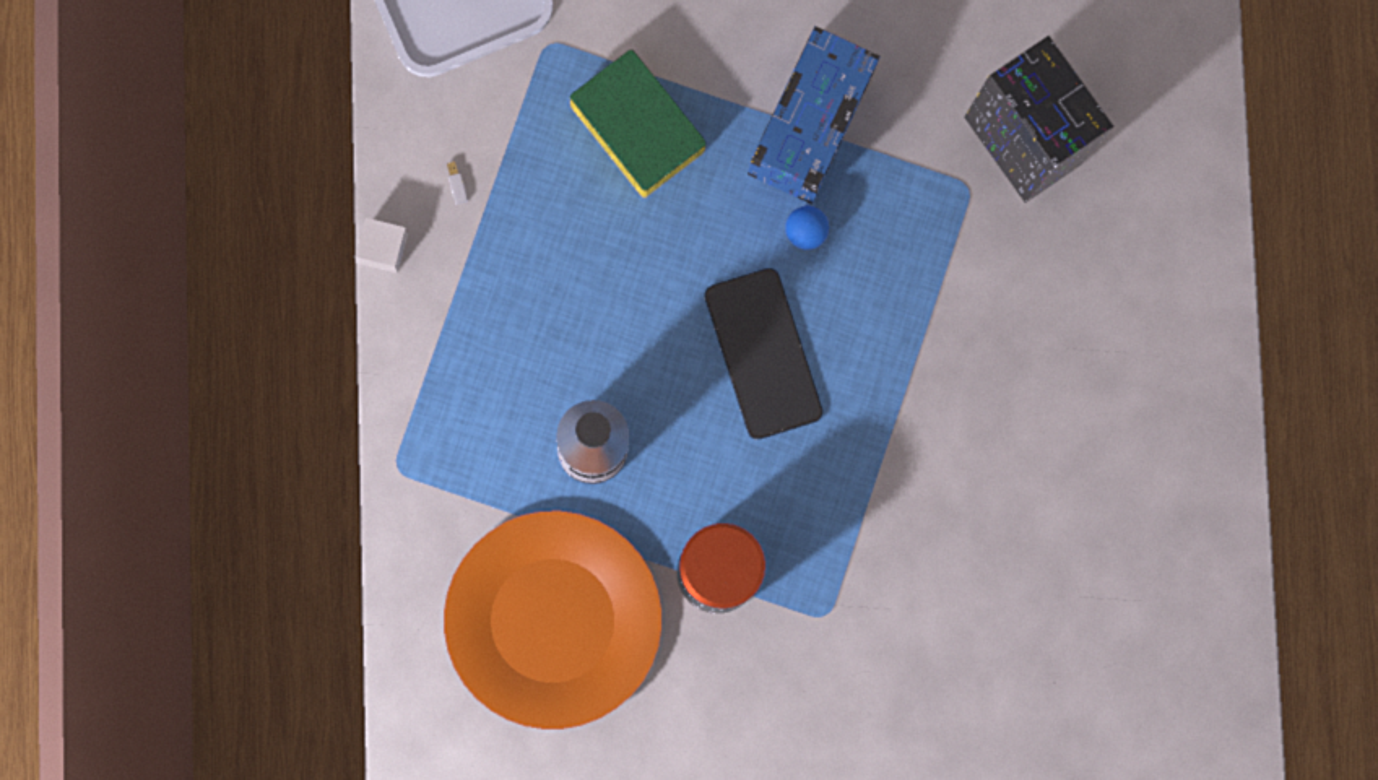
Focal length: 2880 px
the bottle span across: 6 cm
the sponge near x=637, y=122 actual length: 12 cm
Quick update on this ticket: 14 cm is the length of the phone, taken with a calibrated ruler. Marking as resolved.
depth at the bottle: 232 cm
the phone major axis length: 14 cm
